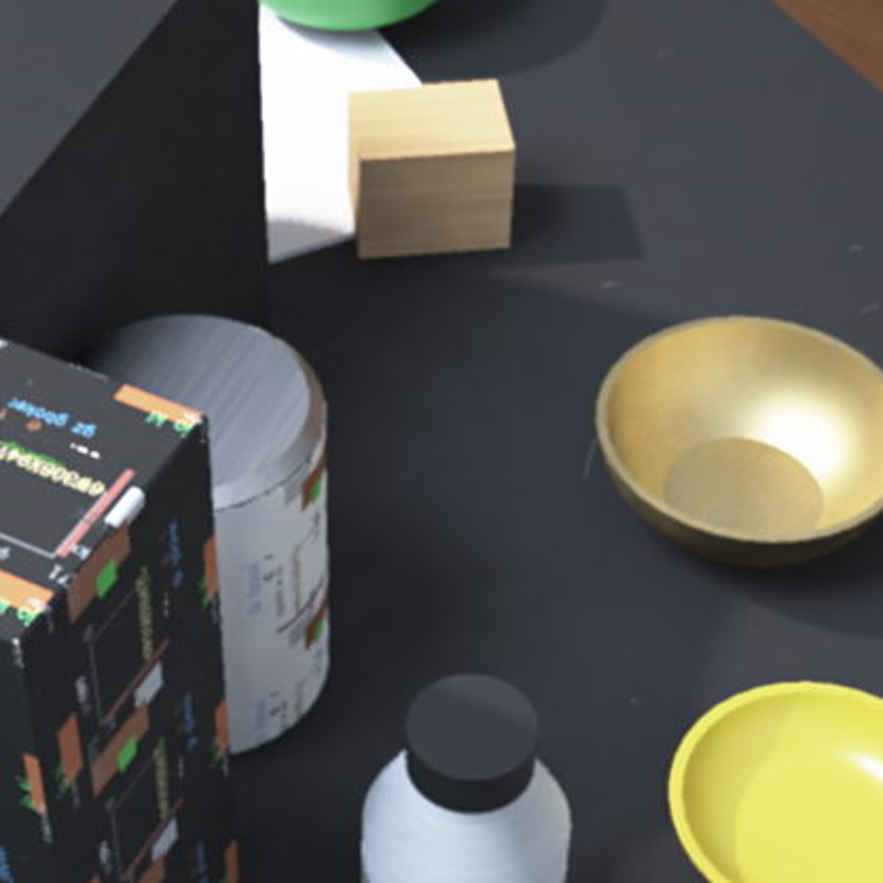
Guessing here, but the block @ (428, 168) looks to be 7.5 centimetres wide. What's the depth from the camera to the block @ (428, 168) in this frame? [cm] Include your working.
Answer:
Actual size: about 5.6 cm
Edge pixels: (348, 174), (513, 163)
Apparent size = sqrt((513 - 348)^2 + (174 - 163)^2) = 165 px
Focal length: about 2310 px
Depth = focal length * actual size / apparent size = 2310 * 5.6 / 165 = 78.4 cm
